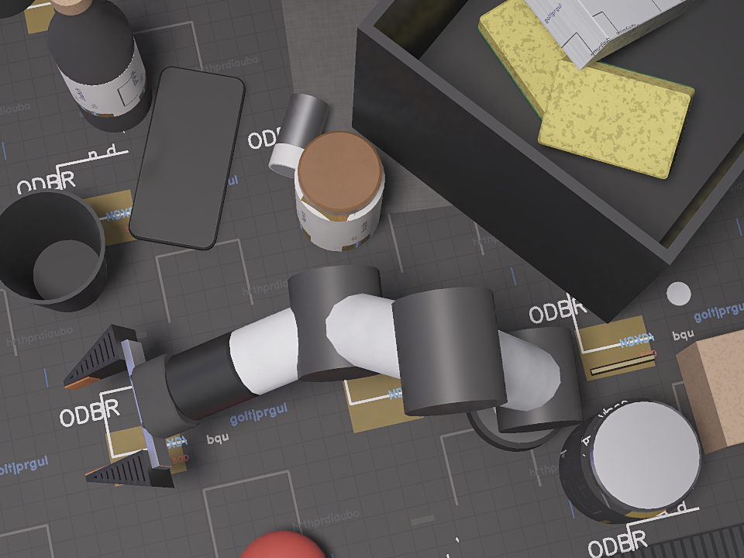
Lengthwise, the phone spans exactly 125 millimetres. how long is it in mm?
It's 125 millimetres long.
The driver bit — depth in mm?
The depth is 1014 millimetres.
